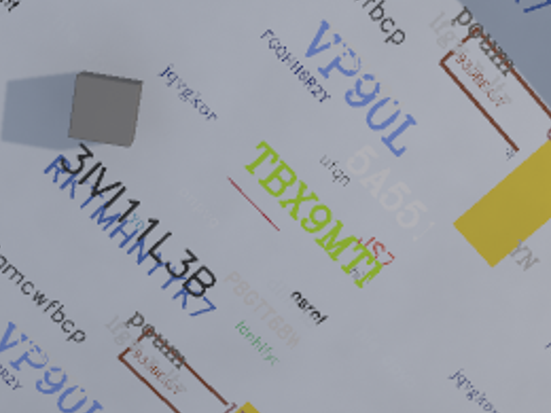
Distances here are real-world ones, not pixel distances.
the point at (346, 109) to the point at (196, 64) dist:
3.2 inches
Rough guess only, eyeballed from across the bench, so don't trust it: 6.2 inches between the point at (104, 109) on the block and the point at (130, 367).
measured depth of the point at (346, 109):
17.8 inches
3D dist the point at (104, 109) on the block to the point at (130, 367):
5.9 inches
